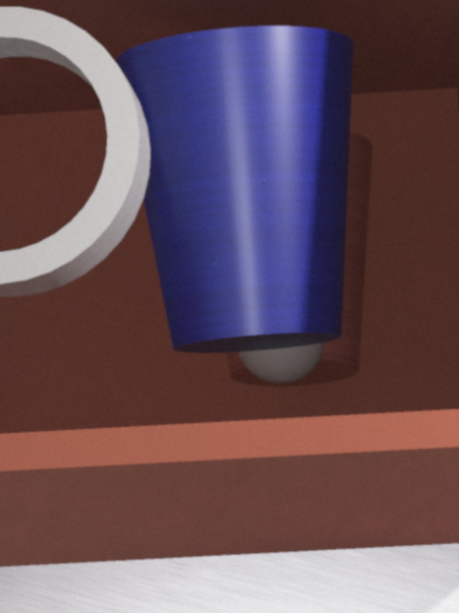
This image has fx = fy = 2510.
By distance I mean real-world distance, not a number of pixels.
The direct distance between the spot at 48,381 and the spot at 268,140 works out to 8 inches.
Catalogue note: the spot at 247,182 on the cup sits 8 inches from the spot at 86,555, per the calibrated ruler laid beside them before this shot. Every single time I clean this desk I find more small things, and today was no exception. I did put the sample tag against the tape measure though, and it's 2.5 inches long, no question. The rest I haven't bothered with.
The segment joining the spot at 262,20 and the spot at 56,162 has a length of 5 inches.
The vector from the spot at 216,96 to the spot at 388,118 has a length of 8 inches.
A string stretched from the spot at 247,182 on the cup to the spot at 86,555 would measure 8 inches.
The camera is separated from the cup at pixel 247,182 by 35 inches.
